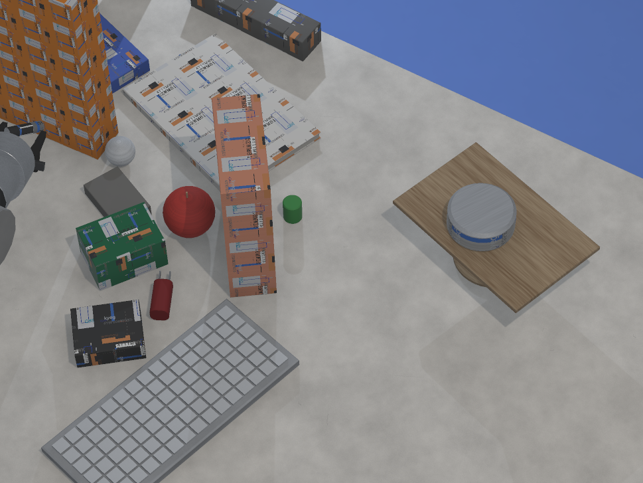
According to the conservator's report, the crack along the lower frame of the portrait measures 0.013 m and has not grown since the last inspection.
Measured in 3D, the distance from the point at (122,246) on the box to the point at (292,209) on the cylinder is 0.22 m.
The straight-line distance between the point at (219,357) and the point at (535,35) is 1.39 m.
